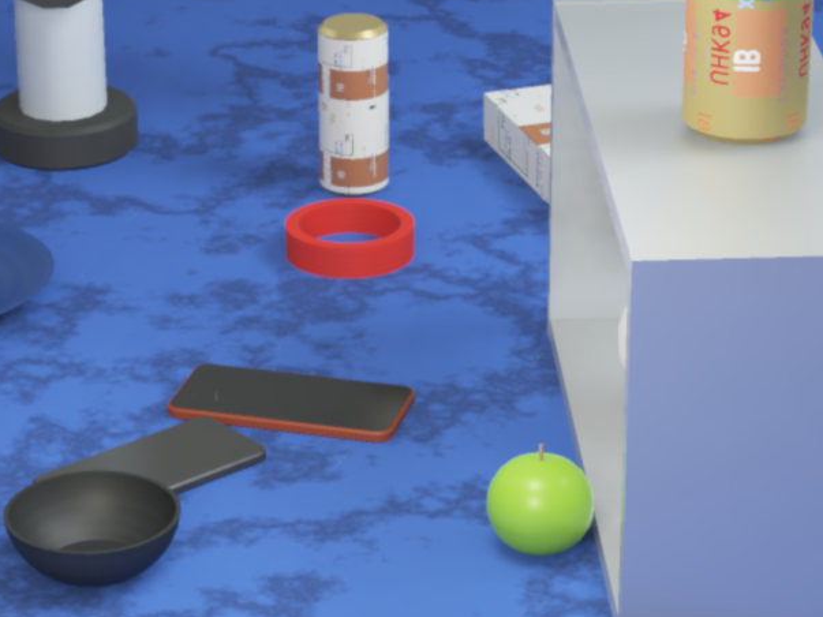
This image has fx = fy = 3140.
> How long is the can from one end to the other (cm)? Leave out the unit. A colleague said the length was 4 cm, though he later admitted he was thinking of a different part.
14
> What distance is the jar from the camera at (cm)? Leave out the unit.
180
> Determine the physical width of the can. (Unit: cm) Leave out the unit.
5
